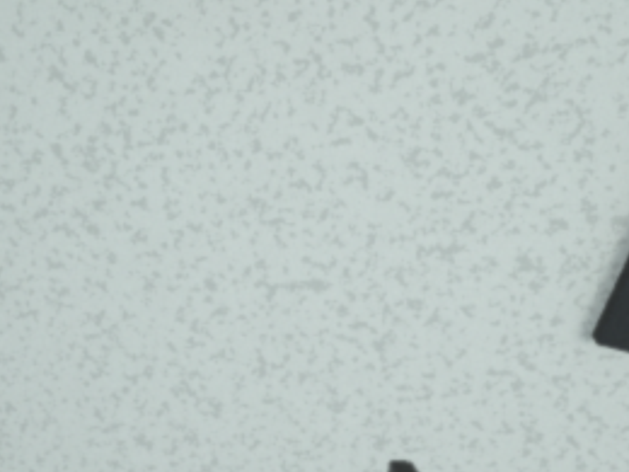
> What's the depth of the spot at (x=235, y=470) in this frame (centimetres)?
About 31.7 centimeters
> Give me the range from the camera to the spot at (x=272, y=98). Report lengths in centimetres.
About 25.4 centimeters
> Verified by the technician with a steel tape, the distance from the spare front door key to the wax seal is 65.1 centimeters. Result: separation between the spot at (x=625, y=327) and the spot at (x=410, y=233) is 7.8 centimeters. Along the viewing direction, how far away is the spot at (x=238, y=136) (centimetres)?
About 26.5 centimeters
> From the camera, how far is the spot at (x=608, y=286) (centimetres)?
About 28.7 centimeters
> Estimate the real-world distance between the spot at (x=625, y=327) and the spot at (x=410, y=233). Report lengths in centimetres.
7.8 centimeters
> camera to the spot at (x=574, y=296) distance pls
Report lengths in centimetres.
About 28.9 centimeters
